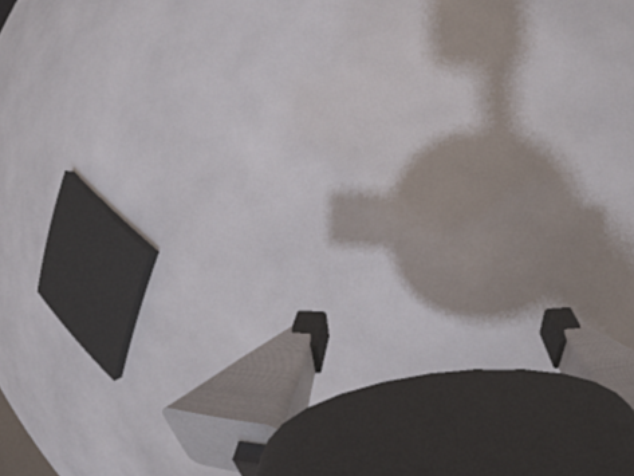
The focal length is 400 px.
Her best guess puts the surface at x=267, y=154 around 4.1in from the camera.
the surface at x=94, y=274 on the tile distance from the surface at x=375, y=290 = 7.4in
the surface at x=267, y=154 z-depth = 8in
